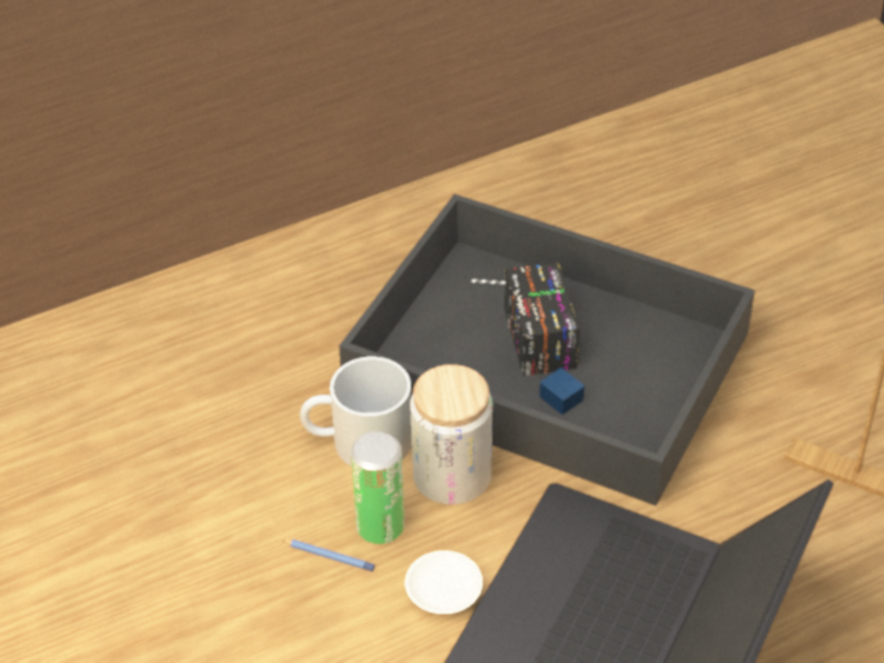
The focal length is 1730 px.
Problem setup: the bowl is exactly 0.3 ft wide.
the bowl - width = 0.3 ft
